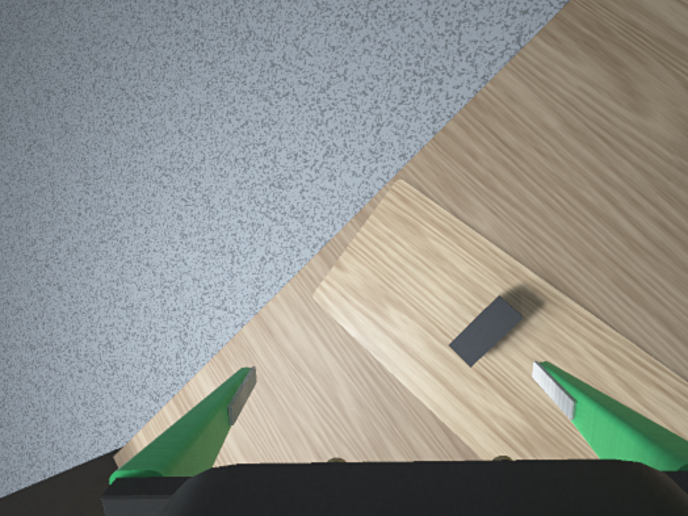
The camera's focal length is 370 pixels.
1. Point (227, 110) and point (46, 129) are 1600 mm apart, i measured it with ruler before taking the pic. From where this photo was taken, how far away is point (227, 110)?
1993 mm
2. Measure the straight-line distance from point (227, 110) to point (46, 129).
1600 mm
